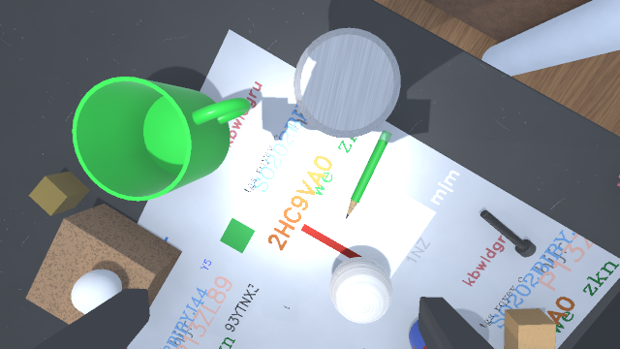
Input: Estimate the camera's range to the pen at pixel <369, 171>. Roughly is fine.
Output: ~11 inches.
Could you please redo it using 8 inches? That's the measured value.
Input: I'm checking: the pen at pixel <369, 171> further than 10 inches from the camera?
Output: No.
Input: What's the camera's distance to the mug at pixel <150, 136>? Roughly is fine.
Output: ~8 inches.
